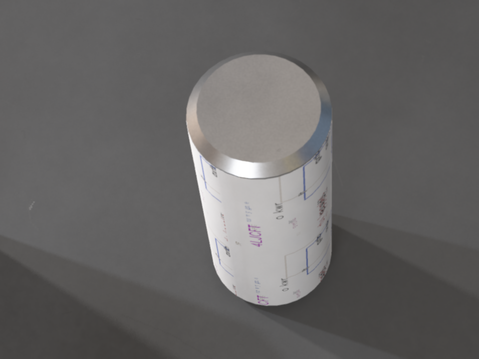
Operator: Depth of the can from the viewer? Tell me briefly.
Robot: Roughly 18.9 in from the viewpoint.
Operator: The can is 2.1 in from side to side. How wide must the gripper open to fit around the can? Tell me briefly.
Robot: 2.1 in wide.
